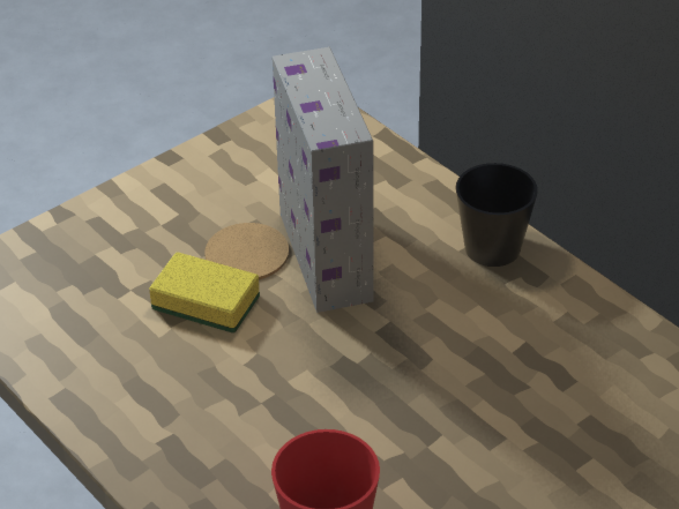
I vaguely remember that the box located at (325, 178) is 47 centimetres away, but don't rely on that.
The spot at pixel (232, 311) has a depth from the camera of 153 centimetres.
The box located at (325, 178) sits 146 centimetres from the camera.
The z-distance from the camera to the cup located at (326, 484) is 135 centimetres.
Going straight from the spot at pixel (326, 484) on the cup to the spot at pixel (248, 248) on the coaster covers 36 centimetres.
